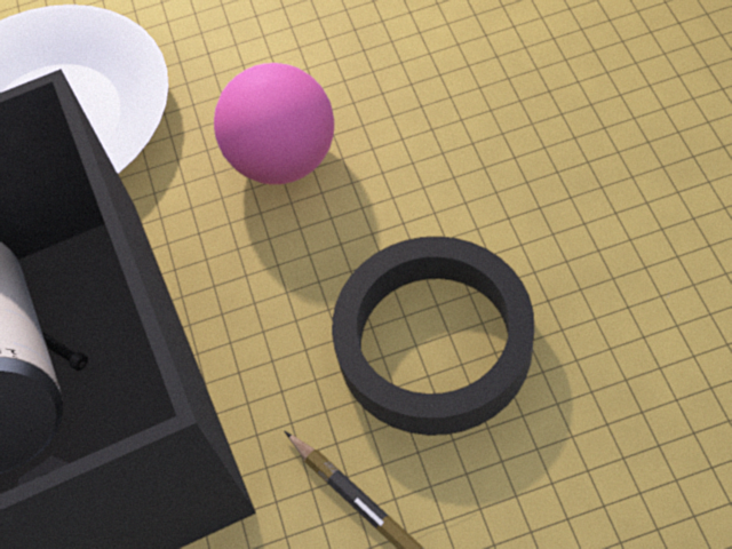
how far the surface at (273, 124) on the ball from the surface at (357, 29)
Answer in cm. 13.6
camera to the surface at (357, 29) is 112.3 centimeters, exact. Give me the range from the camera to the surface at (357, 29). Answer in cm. 112.3
